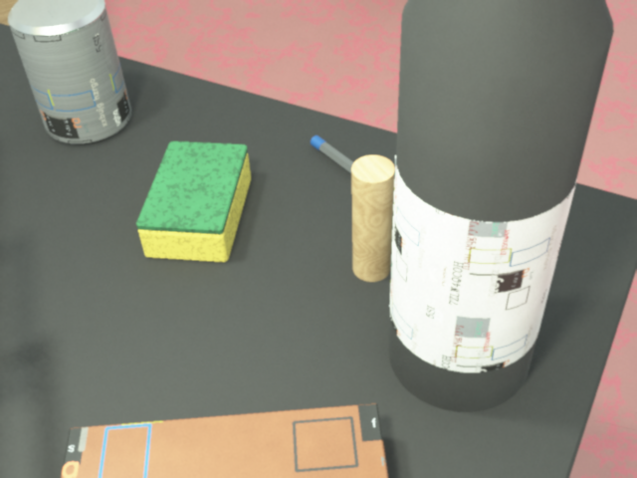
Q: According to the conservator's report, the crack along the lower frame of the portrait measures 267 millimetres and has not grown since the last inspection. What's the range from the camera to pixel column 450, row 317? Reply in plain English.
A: Pixel column 450, row 317 has a depth from the camera of 411 millimetres.
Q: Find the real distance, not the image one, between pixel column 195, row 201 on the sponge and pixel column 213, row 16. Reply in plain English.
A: The distance from pixel column 195, row 201 on the sponge to pixel column 213, row 16 is 1781 millimetres.
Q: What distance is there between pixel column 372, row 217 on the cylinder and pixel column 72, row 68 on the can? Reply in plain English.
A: The segment joining pixel column 372, row 217 on the cylinder and pixel column 72, row 68 on the can has a length of 276 millimetres.
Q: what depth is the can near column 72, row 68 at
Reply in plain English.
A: The can near column 72, row 68 has a depth from the camera of 611 millimetres.
